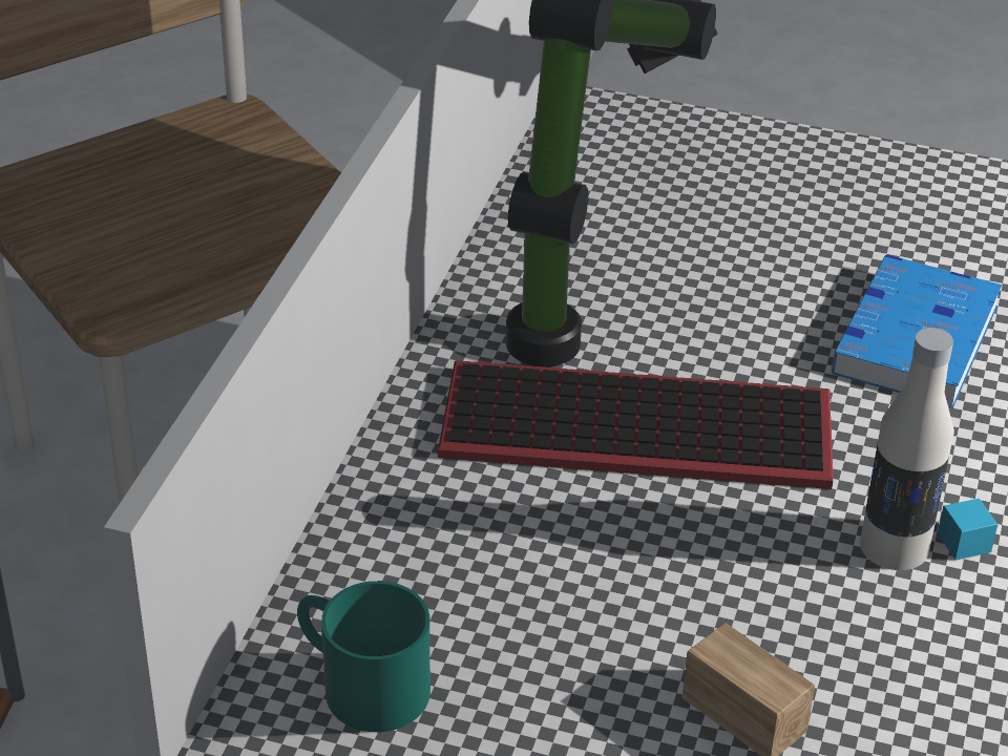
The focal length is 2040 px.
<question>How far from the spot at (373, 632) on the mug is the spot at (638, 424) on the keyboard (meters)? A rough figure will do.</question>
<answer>Around 0.4 m</answer>
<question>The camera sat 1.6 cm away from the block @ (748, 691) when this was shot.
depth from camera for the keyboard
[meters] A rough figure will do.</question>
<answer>Around 1.9 m</answer>
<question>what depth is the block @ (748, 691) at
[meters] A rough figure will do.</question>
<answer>I think there's been a mix-up: it looks like 1.6 m, not 1.6 cm.</answer>
